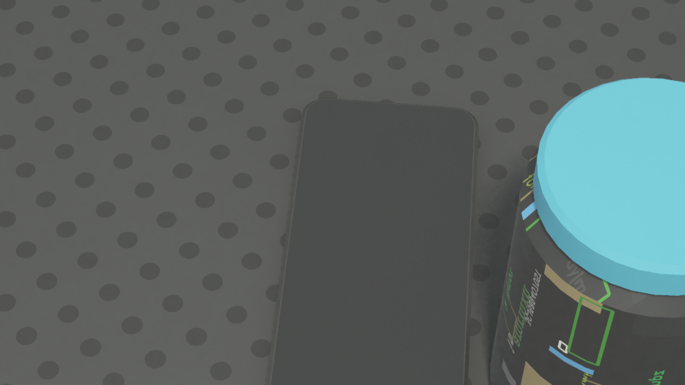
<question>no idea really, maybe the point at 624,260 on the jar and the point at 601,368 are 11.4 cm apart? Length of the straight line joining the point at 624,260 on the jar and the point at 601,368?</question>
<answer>~5.4 cm</answer>
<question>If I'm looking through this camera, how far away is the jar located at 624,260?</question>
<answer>~44.8 cm</answer>
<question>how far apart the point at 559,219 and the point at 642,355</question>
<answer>~5.4 cm</answer>
